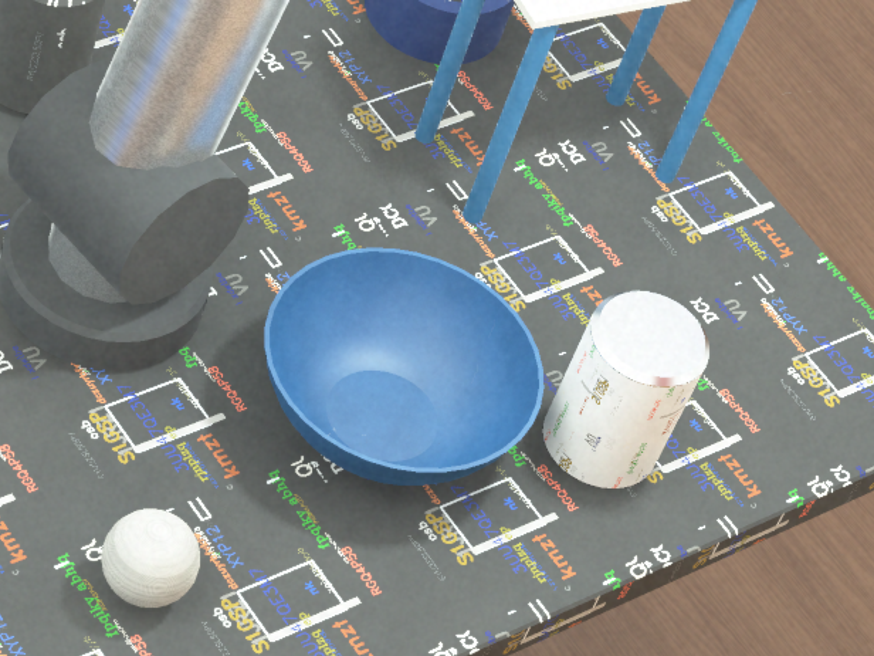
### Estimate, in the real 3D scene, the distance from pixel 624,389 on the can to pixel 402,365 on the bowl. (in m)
roughly 0.16 m

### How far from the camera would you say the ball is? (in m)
roughly 1.73 m

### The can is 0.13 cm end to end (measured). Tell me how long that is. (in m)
I think there's been a mix-up: it looks like 0.13 m, not 0.13 cm.

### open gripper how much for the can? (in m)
roughly 0.07 m

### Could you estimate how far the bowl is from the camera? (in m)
roughly 1.91 m

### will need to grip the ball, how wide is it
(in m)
roughly 0.05 m

